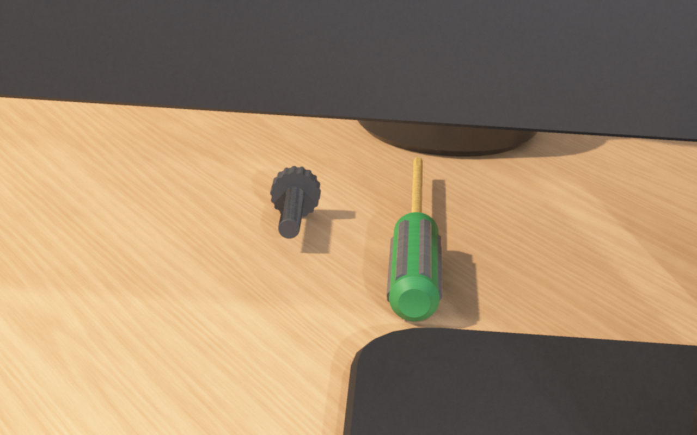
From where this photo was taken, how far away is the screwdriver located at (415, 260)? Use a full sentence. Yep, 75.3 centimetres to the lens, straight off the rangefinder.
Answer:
The range from the camera to the screwdriver located at (415, 260) is 75.3 centimetres.
